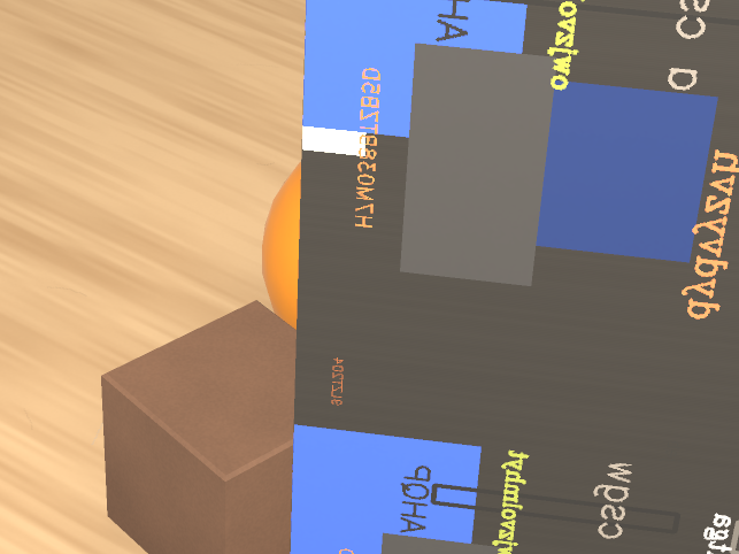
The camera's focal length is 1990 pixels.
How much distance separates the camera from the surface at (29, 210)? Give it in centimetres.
Around 55.5 centimeters.
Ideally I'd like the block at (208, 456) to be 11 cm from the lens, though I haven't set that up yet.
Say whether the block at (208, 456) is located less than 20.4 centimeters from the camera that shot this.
No.
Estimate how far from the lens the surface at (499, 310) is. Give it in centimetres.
Around 25.9 centimeters.
